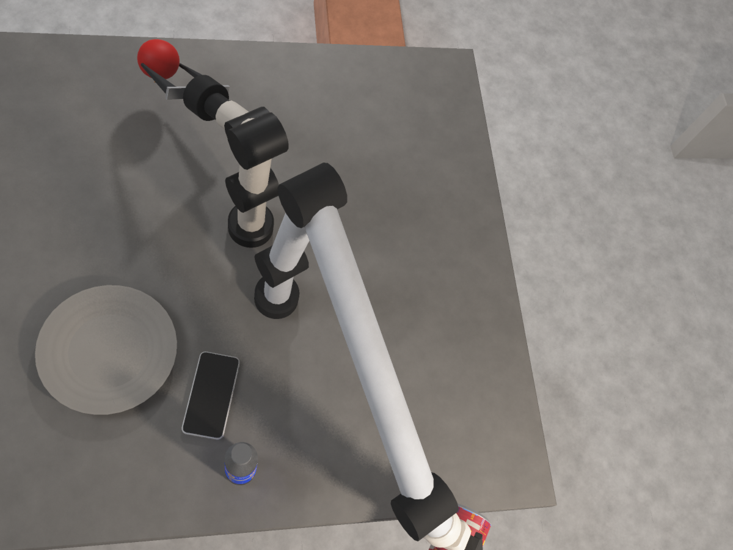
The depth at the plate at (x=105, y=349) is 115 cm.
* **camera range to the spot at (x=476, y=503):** 115 cm
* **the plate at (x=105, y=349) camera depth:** 115 cm
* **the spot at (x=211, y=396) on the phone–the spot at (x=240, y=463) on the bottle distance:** 18 cm
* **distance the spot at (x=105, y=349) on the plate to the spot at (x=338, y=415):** 37 cm
